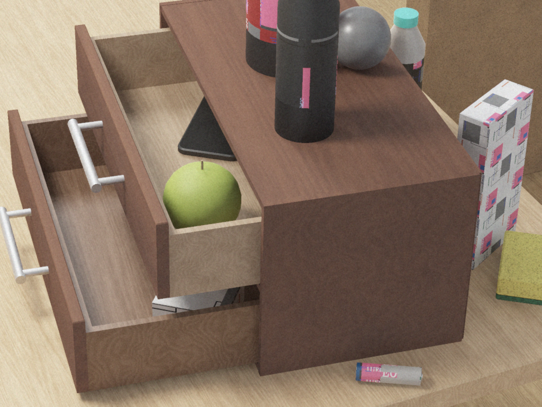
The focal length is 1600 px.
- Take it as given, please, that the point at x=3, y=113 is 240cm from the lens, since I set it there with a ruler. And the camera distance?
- 240cm.
